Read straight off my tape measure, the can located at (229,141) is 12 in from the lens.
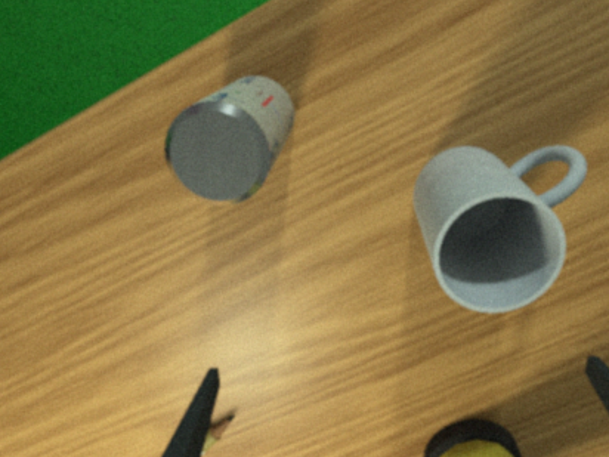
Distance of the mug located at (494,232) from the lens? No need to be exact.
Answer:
18 in
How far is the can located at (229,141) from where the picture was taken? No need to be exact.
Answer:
12 in
